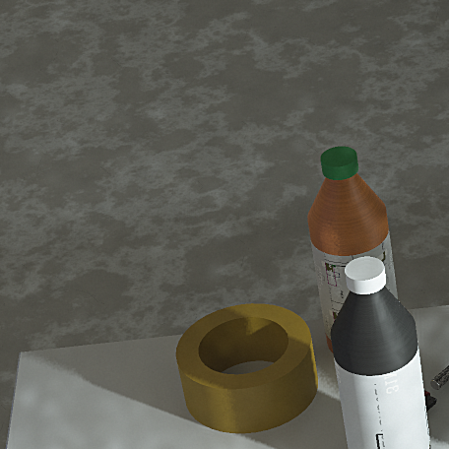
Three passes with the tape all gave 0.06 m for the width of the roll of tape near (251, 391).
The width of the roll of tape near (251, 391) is 0.06 m.
